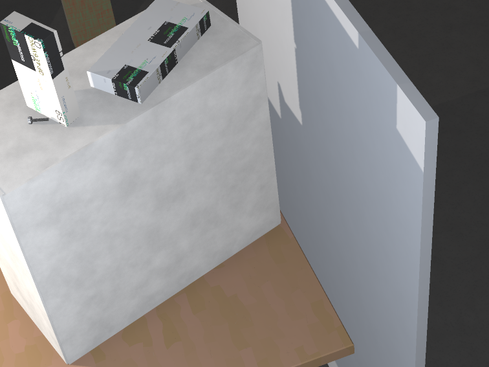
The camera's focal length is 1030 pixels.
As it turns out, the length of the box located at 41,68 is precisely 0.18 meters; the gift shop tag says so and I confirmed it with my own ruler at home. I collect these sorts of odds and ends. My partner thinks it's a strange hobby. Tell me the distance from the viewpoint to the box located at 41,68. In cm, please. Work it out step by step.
Real span = 18.0 cm (from the question)
Edges: (24, 15), (59, 123)
Span in pixels = √((59 - 24)² + (123 - 15)²) = 114 px
Depth = focal length · real span / span in pixels = 1030 · 18.0 / 114 = 162.6 cm
